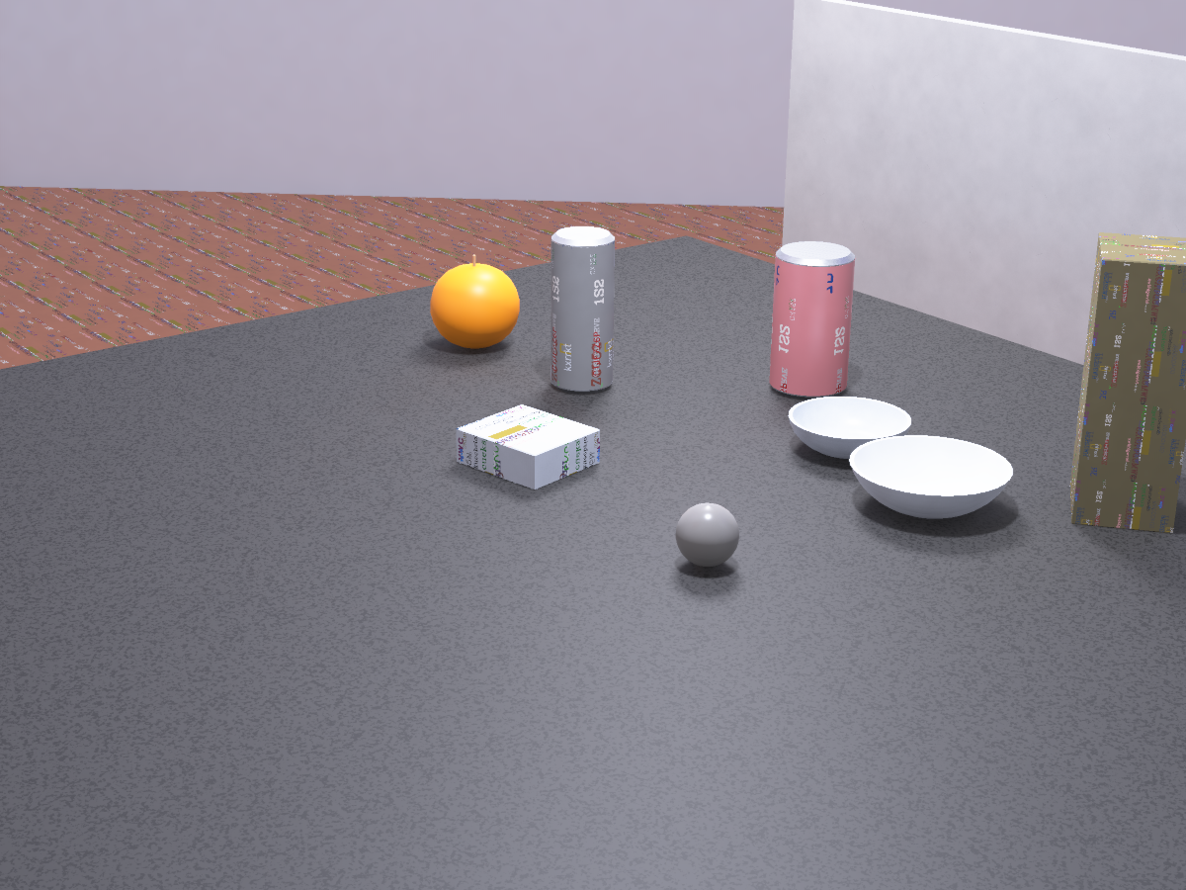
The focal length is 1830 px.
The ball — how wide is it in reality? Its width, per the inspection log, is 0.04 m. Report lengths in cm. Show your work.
True span = 4.0 cm (from the question)
Answer: 4.0 cm
